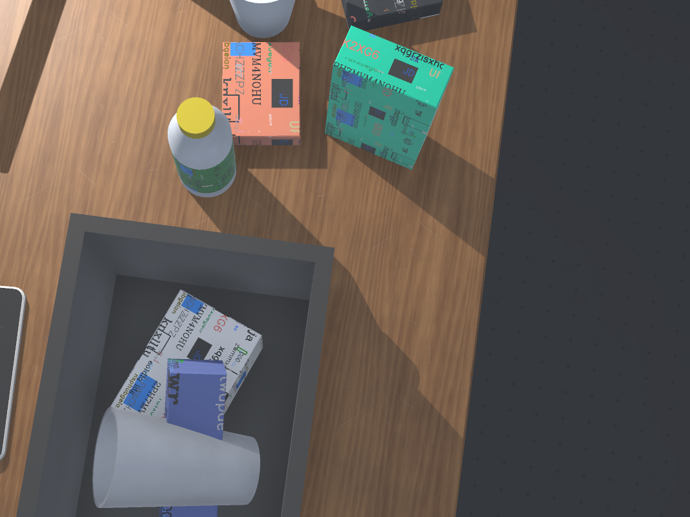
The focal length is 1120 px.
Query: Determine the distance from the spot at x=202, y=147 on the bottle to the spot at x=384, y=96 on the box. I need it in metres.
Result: 0.151
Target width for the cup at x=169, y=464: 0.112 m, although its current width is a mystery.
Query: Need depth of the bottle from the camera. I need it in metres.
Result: 0.905
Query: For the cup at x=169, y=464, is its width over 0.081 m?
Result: no
